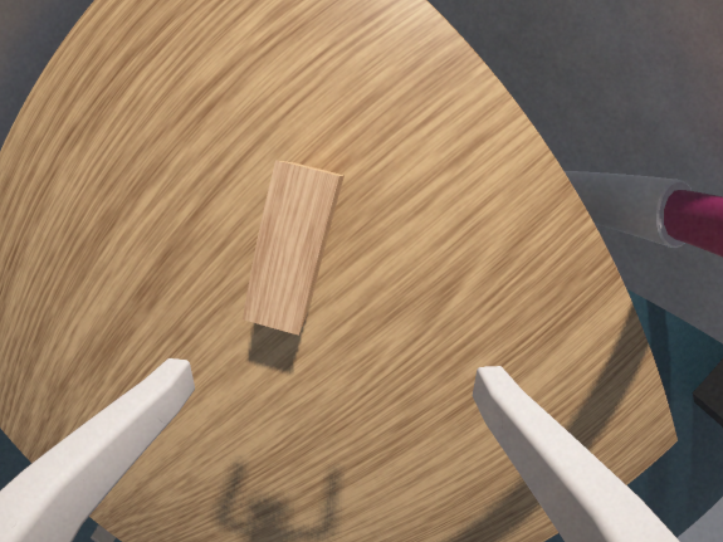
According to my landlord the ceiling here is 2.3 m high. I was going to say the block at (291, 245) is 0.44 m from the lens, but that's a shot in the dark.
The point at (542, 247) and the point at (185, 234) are 0.396 m apart.
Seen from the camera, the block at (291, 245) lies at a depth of 0.29 m.
